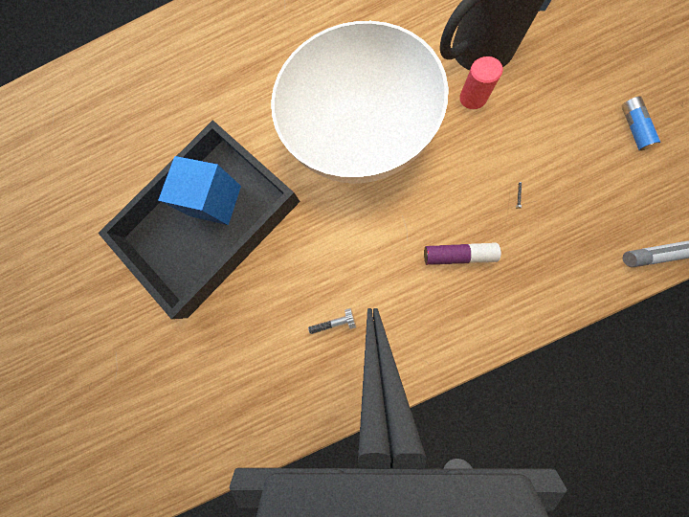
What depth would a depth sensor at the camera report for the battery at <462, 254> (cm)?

24.7

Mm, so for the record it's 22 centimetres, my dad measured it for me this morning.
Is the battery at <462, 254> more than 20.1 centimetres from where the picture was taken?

yes

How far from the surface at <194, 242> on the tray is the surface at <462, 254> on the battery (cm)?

24.5

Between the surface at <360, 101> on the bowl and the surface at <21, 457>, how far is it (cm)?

45.7

